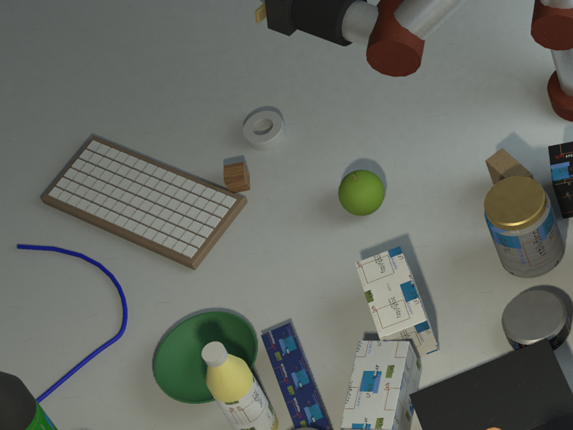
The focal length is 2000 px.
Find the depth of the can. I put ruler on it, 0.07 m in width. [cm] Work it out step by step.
Physical size = 7.0 cm (as stated)
Edge pixels: (502, 320), (569, 320)
Size in the image = 569 − 502 = 67 px
Depth = focal length × physical size / size in the image = 2000 × 7.0 / 67 = 209.0 cm
